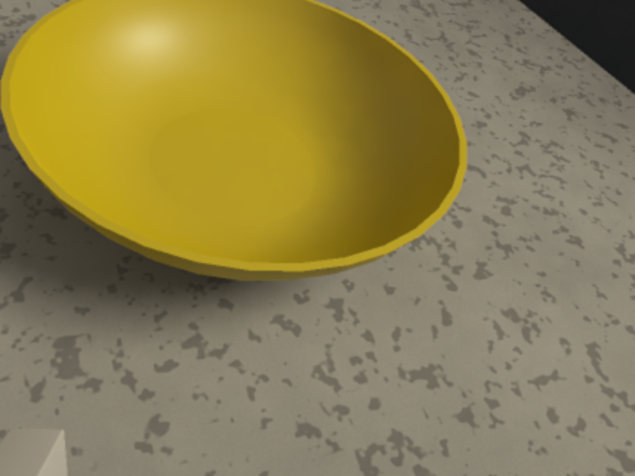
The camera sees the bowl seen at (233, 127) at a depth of 11.2 inches.
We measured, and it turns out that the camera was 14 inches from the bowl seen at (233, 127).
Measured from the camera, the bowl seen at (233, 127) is 14 inches away.
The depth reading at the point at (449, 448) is 10.3 inches.
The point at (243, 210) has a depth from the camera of 12.4 inches.
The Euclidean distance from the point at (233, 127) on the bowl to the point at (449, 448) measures 8.1 inches.
